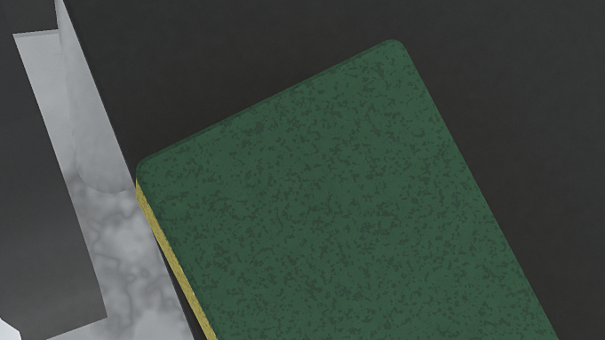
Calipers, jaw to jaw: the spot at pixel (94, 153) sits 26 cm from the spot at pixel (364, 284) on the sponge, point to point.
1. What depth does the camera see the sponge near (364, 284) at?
53.4 cm.
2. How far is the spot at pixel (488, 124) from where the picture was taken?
That's 57.6 cm.
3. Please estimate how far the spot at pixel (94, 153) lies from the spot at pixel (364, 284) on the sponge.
That's given as 26 cm.
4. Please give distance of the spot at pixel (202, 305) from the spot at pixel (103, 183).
I get 30.4 cm.
